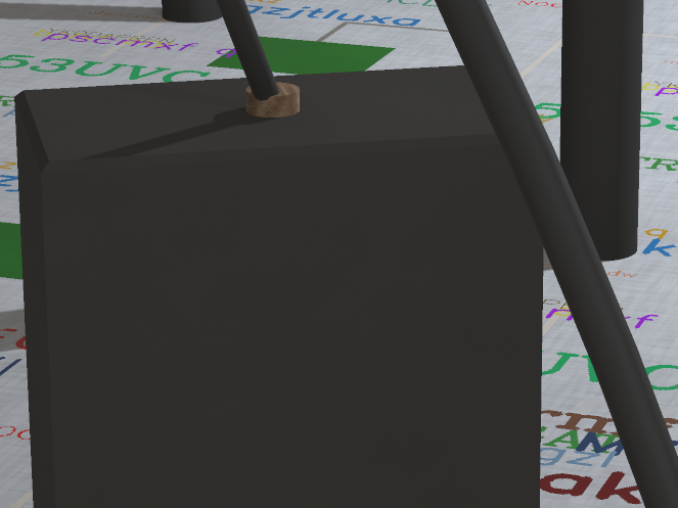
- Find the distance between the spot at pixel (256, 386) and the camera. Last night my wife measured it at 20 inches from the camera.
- 20 inches
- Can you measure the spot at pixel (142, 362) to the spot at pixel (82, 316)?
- 0.5 inches
